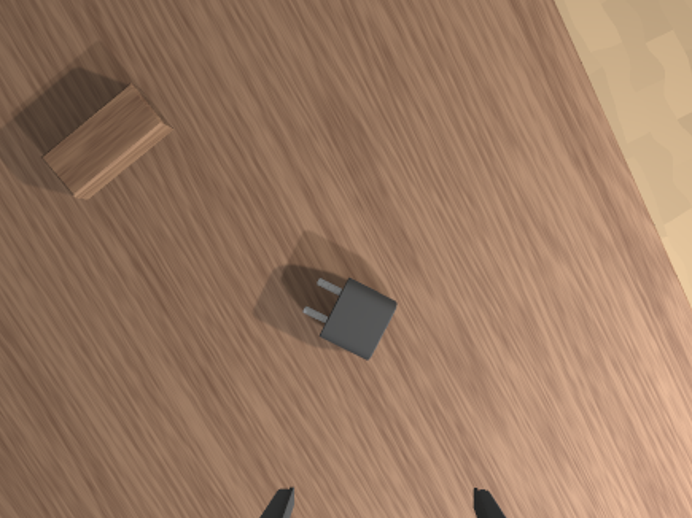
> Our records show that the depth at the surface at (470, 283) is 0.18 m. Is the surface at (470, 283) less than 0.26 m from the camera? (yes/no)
yes
